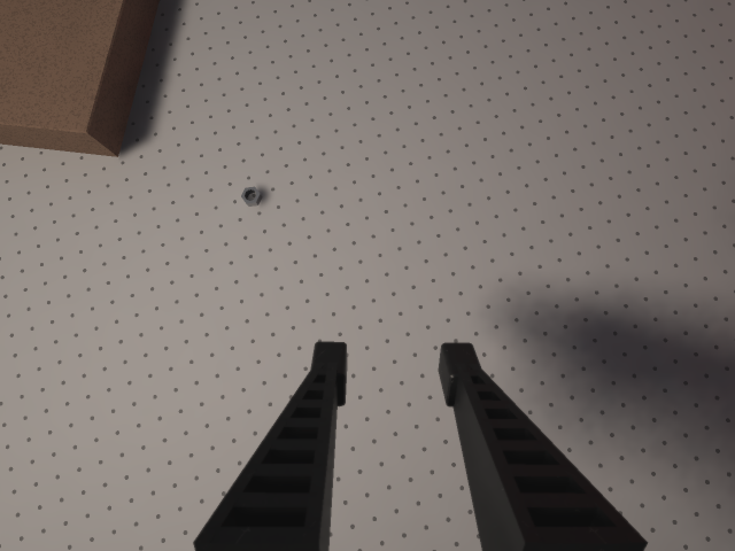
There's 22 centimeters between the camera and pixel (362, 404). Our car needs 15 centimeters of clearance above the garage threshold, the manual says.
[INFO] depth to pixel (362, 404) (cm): 22
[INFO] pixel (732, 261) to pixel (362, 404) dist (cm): 21
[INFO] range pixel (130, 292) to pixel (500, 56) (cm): 25
